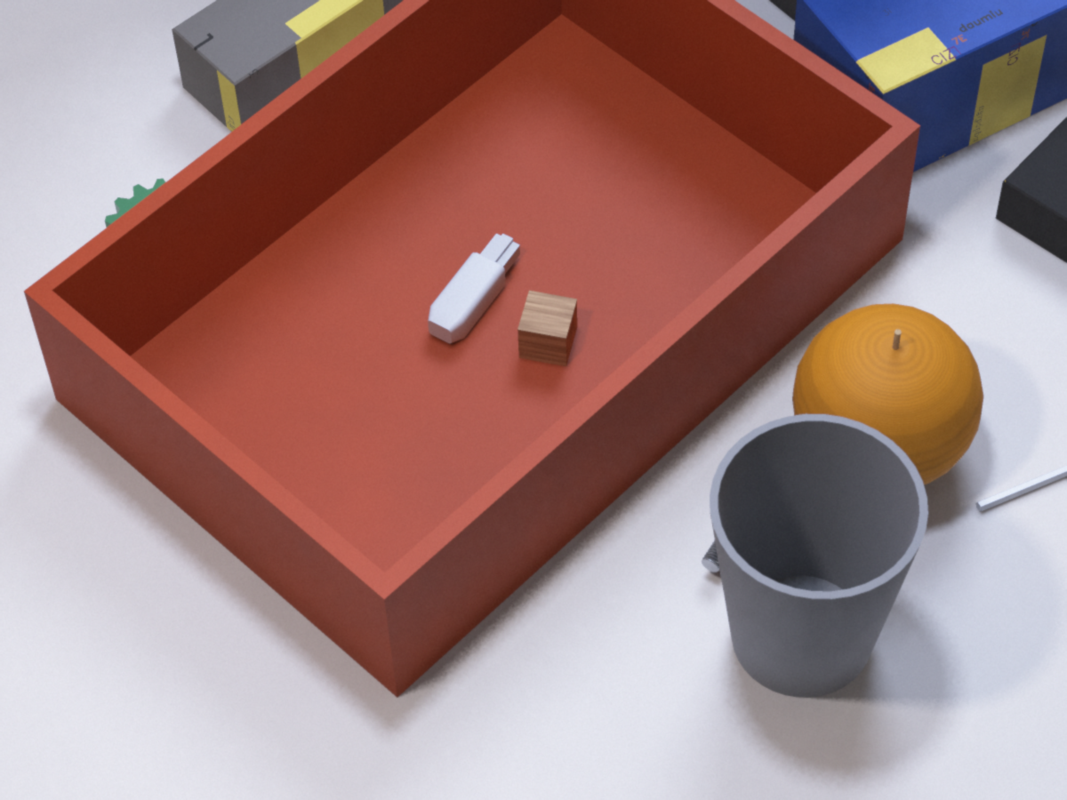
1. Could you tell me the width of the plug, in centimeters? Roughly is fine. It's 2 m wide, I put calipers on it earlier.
It looks closer to 2 centimetres, so I'd double-check that 2 m.
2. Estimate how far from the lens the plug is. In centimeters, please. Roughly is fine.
Around 111 centimetres.
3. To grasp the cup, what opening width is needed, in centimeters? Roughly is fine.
Around 7 centimetres.
